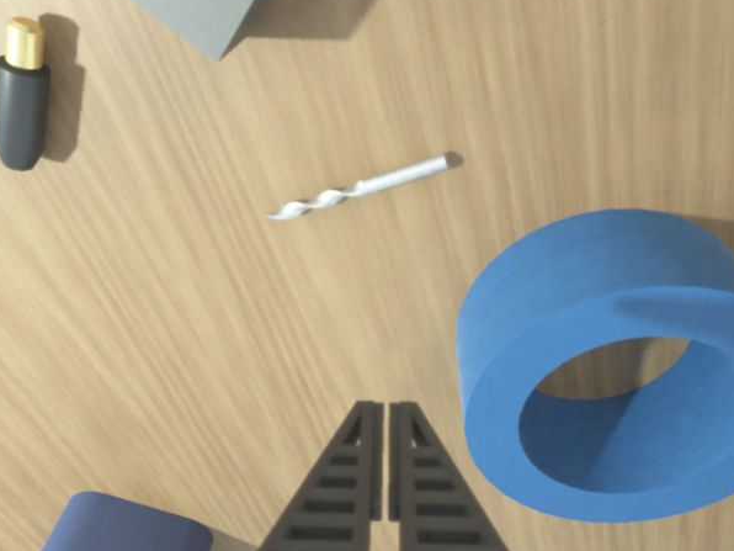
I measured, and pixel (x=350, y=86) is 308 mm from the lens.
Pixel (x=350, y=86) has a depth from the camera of 308 mm.
